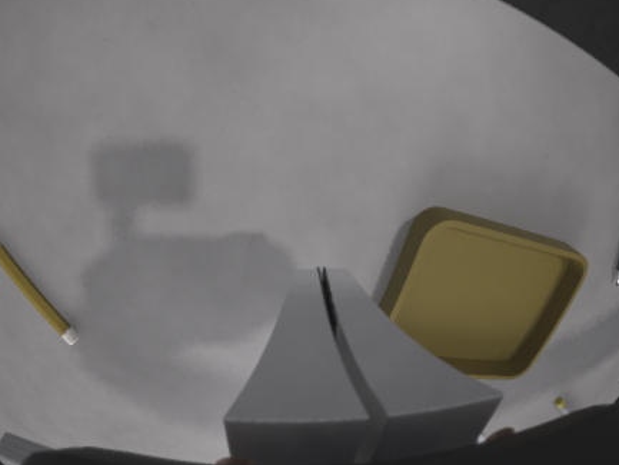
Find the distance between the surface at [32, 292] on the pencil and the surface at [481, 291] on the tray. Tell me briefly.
My estimate is 286 mm.
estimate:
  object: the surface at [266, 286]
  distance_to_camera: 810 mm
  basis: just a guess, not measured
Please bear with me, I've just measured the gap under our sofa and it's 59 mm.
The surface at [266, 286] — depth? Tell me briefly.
Approximately 188 mm.
